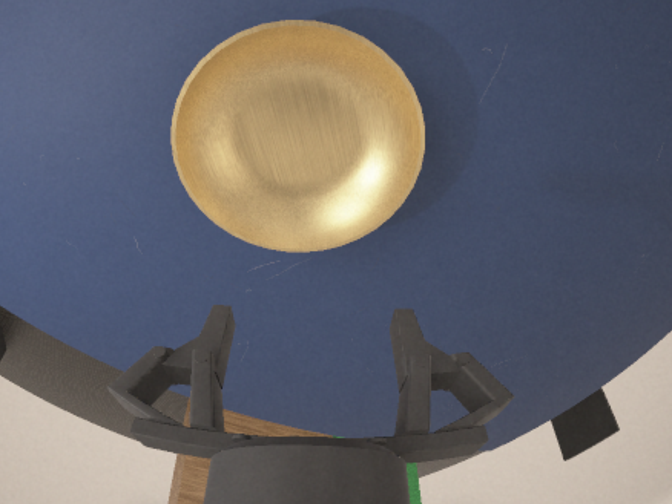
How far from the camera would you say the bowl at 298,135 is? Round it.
Depth: 23 cm.
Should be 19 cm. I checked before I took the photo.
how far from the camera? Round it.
You said it's 19 cm.
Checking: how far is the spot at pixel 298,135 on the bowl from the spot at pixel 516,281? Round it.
It comes to 23 cm.
